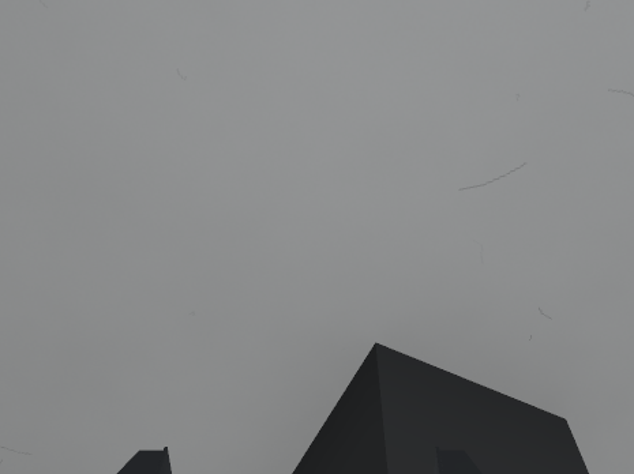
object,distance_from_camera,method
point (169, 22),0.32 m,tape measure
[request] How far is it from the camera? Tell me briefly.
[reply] It's 0.32 m.
